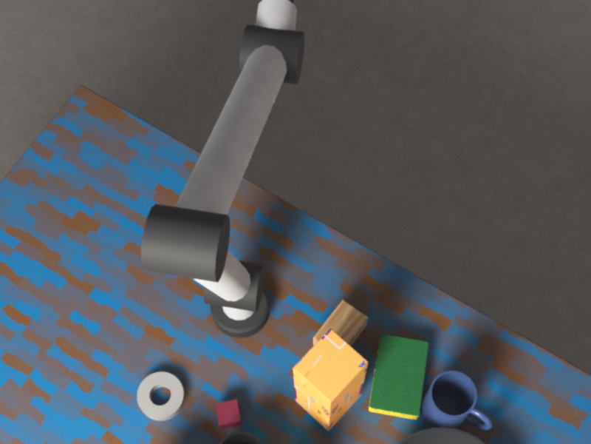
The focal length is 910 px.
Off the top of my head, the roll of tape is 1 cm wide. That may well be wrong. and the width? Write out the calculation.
Depth ≈ 135.5 cm
Edge pixels: (144, 413), (177, 379)
Size in the image = sqrt((177 - 144)^2 + (413 - 379)^2) = 47 px
Actual size = depth * size in the image / focal length = 135.5 * 47 / 910 = 7.0 cm
